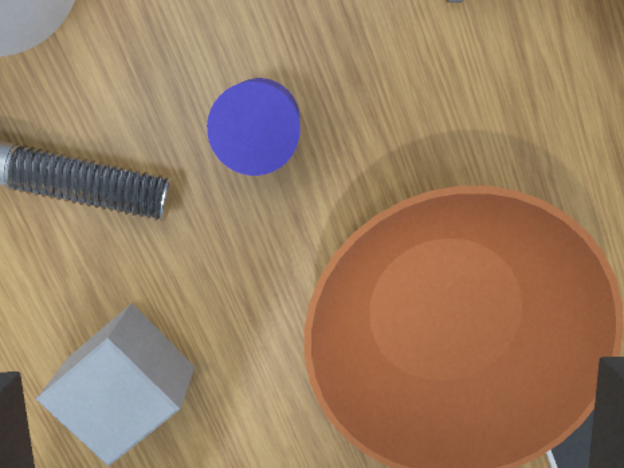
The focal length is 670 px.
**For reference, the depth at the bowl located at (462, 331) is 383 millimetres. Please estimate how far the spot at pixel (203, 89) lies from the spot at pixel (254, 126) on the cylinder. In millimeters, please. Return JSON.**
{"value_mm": 61}

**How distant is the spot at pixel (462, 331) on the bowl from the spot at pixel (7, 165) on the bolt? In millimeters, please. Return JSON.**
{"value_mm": 260}

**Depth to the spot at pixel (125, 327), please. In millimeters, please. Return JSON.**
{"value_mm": 353}

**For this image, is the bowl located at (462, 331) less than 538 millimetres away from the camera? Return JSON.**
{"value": true}

